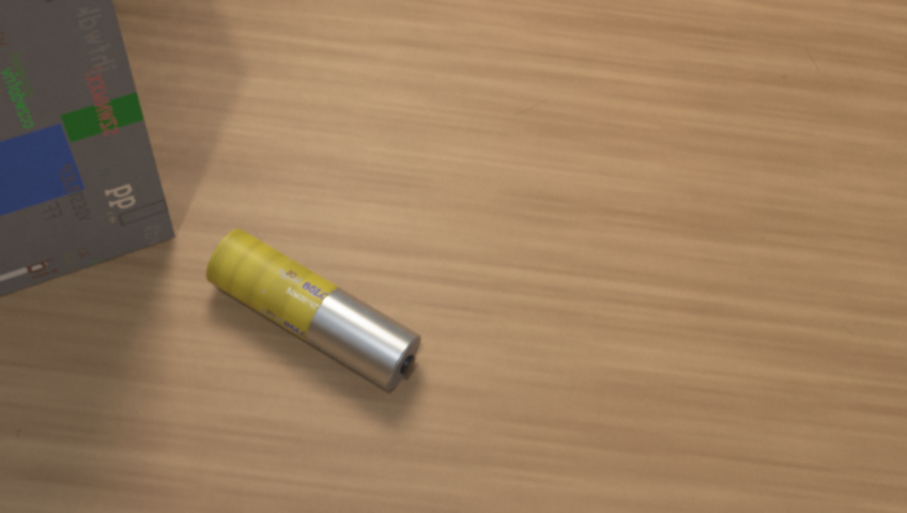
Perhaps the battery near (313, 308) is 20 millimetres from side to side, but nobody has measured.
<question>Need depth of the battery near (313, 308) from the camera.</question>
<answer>262 millimetres</answer>
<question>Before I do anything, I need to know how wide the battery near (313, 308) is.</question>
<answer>14 millimetres</answer>
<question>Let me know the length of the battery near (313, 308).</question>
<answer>52 millimetres</answer>
